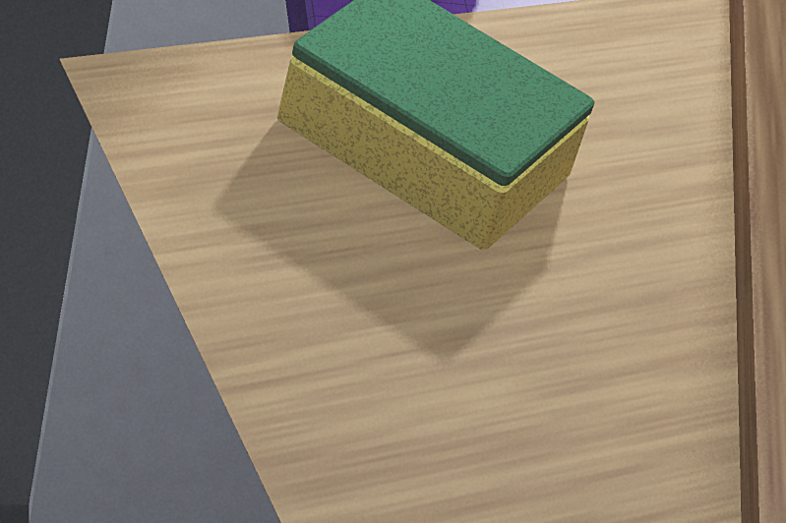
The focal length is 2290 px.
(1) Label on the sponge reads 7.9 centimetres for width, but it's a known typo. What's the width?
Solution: 6.5 centimetres
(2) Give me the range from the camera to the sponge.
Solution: About 75.1 centimetres.
